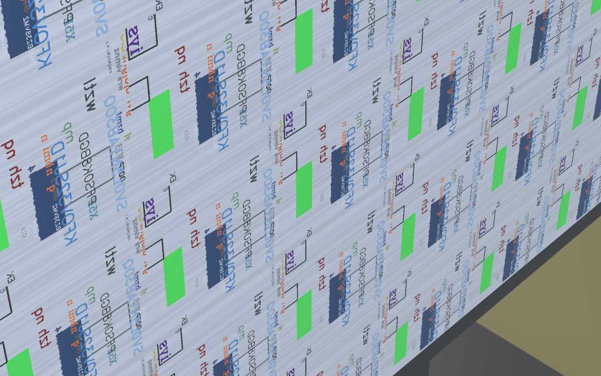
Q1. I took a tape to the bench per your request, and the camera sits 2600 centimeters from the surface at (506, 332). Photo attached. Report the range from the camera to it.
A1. That 2600 centimeters doesn't fit this picture. I'd estimate 68.6 centimeters.

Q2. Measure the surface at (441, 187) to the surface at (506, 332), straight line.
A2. 21.2 centimeters.

